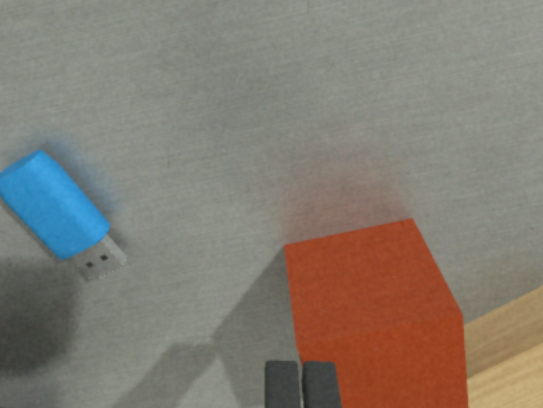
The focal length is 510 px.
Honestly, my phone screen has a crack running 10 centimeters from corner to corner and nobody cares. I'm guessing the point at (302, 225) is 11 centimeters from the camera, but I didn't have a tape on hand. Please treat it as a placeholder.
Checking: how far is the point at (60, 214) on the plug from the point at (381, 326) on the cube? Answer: around 9 centimeters
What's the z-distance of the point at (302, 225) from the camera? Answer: around 16 centimeters
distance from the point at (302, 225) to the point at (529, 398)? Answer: around 10 centimeters
